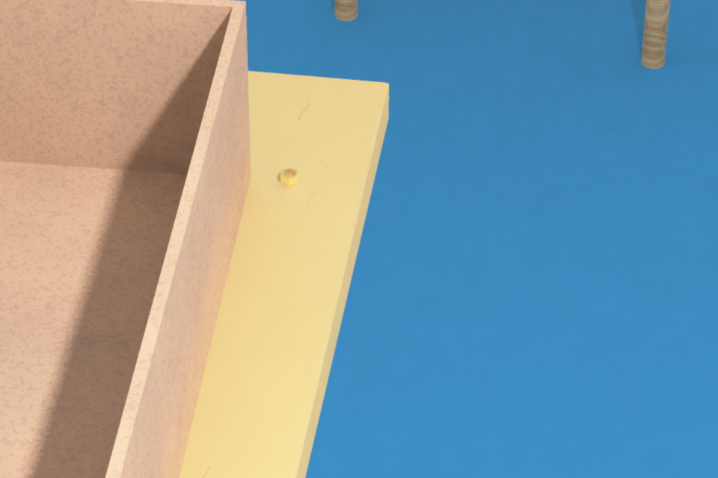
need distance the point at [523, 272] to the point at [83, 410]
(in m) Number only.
1.49
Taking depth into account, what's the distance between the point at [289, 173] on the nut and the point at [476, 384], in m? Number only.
1.18
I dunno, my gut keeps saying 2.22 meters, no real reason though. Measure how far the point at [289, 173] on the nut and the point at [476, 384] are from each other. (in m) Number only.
1.18
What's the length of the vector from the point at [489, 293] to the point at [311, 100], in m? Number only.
1.23
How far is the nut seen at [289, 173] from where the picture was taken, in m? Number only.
1.48
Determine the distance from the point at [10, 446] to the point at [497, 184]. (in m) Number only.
1.64
